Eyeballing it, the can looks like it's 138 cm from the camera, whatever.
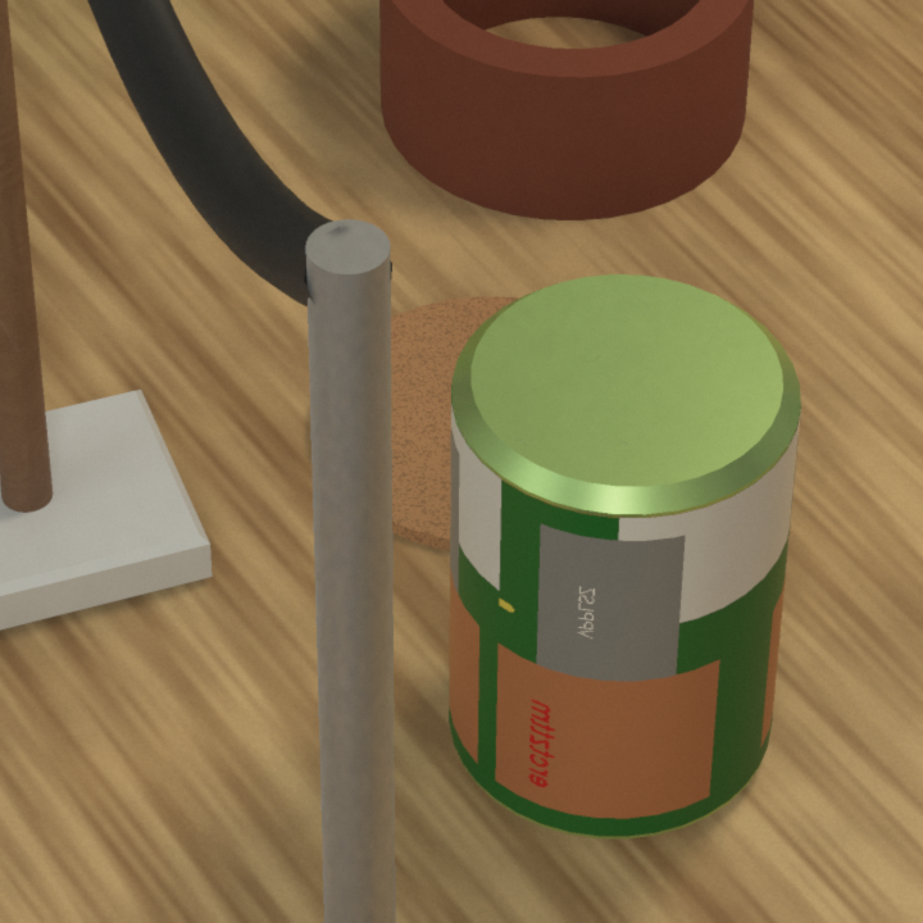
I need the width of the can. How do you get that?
Depth ~ 83.1 cm
Edge pixels: (450, 554), (786, 558)
Span in the image = sqrt((786 - 450)**2 + (558 - 554)**2) = 336 px
Focal length ~ 3870 px
Actual span = depth * span in the image / focal length = 83.1 * 336 / 3870 = 7.2 cm
